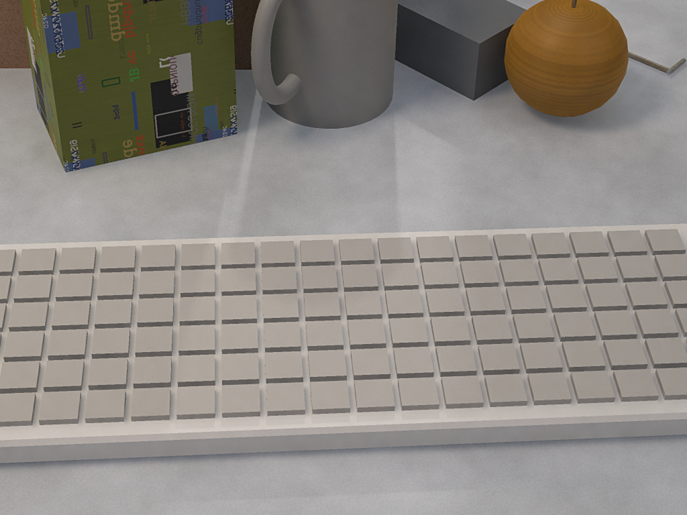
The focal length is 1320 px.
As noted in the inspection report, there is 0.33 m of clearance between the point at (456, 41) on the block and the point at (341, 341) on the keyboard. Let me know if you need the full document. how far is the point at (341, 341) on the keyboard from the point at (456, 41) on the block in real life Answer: 0.33 m
